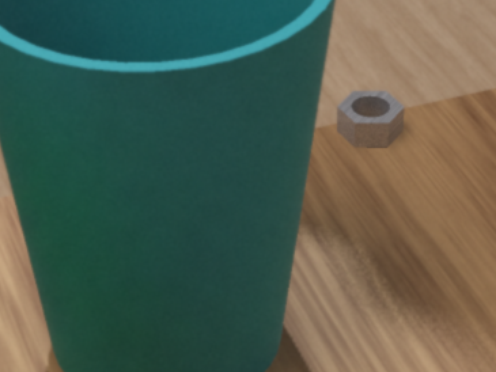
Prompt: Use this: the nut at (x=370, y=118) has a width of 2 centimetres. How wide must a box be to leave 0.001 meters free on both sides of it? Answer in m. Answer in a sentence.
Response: Going by the figure you gave, it's 0.022 meters.

